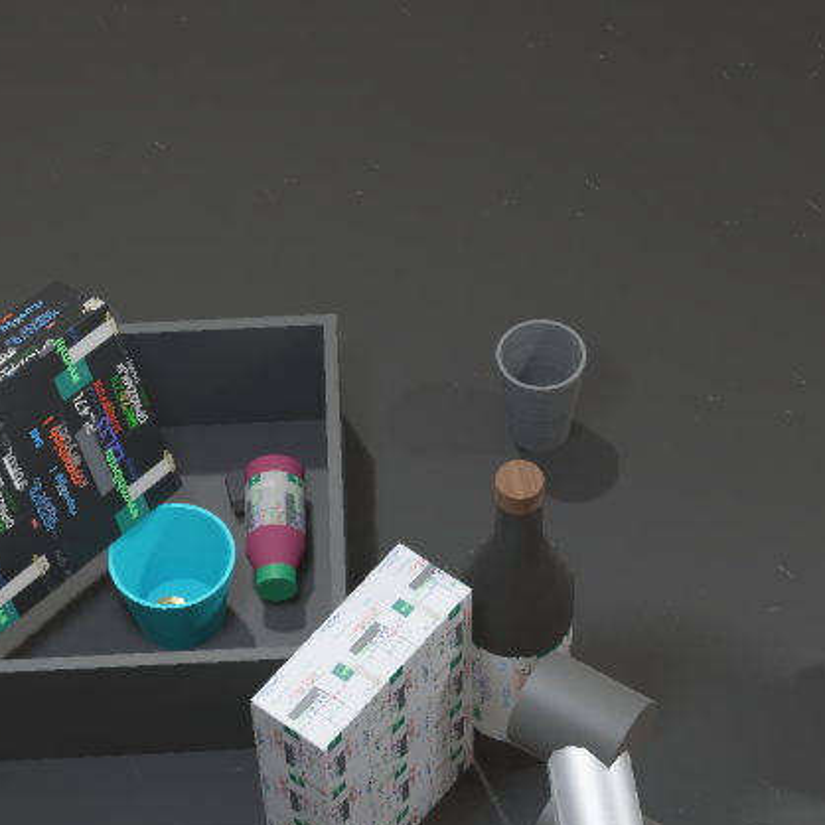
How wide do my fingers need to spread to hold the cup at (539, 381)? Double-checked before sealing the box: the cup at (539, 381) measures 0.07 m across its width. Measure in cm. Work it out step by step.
True size = 7.0 cm (as stated)
So the width is 7.0 cm.
